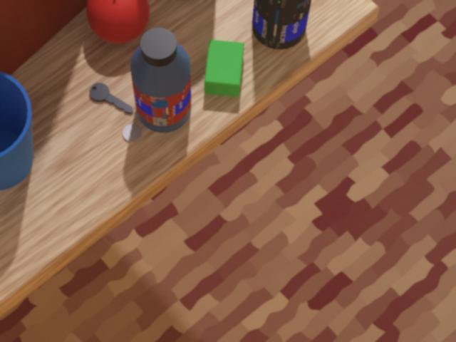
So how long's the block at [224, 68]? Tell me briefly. It's about 5.1 cm long.
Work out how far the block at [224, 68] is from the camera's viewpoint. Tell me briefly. The camera is 89.3 cm from the block at [224, 68].
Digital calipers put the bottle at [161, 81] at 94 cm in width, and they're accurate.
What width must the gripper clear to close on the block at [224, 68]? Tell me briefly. roughly 3.3 cm
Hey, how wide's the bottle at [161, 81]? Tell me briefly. I think there's been a mix-up: it looks like 5 cm, not 94 cm.
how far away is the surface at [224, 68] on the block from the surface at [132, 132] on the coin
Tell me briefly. 10.5 cm
